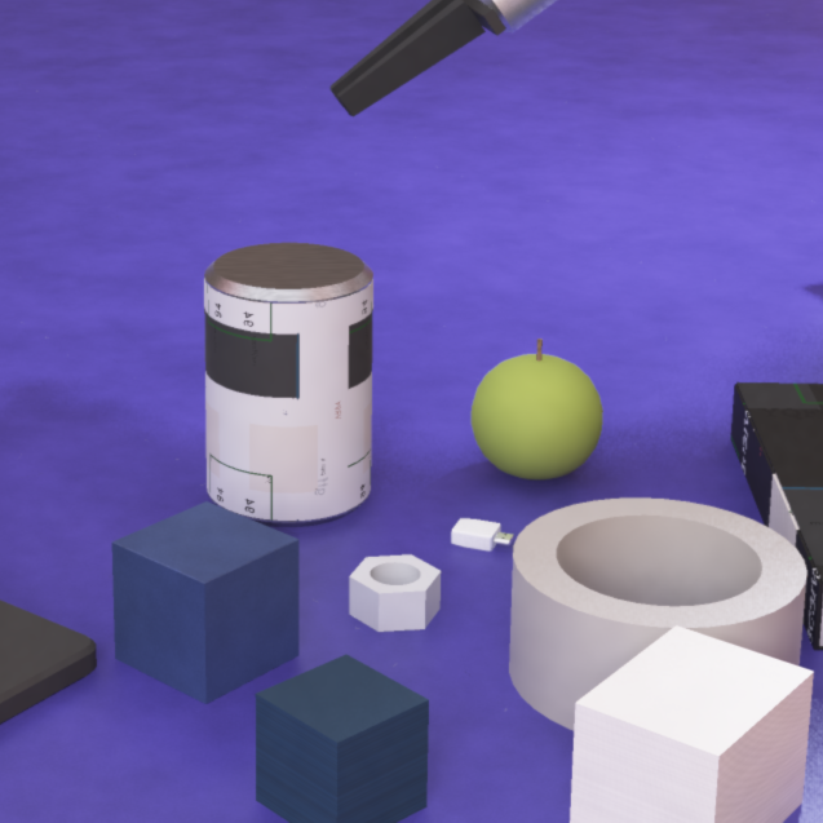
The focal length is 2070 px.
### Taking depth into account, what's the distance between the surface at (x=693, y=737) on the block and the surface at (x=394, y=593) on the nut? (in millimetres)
186 millimetres.

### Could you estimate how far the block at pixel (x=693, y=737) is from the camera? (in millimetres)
648 millimetres.

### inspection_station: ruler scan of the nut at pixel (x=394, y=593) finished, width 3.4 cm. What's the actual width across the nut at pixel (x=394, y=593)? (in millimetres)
34 millimetres.

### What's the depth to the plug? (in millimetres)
839 millimetres.

